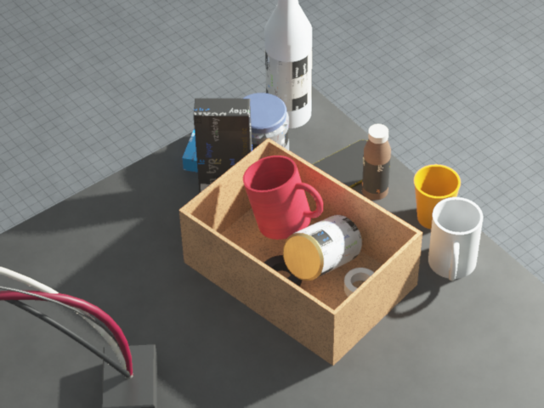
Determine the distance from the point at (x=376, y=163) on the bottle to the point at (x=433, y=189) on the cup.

Around 0.3 ft.

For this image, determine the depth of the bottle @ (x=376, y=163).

7.1 ft from the camera.

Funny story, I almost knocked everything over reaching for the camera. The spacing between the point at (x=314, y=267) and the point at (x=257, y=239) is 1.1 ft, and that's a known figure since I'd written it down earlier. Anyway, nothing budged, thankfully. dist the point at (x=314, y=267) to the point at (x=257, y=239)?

That's given as 1.1 ft.

